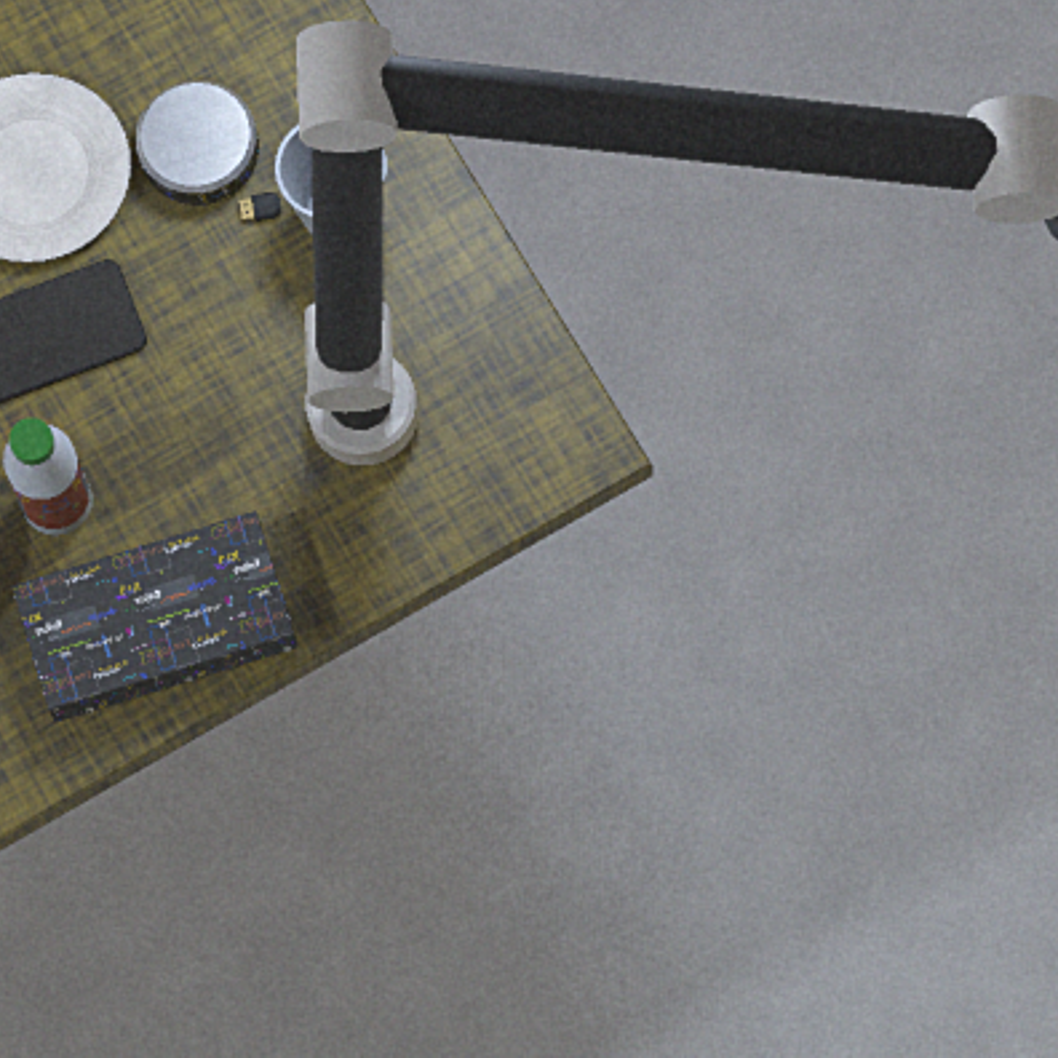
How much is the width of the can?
Approximately 0.08 m.
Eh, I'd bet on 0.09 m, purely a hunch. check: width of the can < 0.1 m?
Yes.
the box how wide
Approximately 0.1 m.
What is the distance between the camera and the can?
Approximately 4.54 m.
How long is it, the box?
Approximately 0.17 m.
